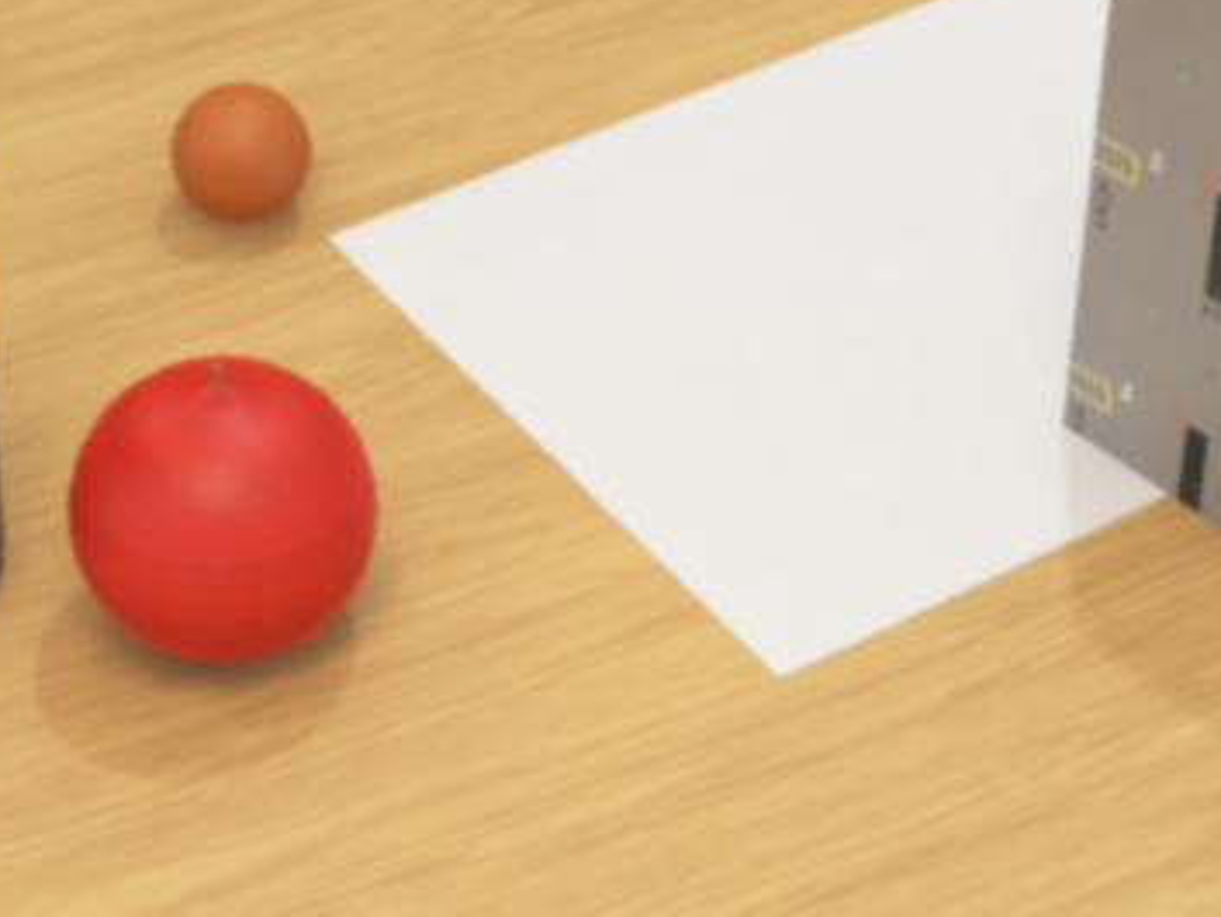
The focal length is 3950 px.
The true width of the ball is 4.1 centimetres.
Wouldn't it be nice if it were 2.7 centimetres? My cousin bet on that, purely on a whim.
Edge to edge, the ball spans 4.1 centimetres.
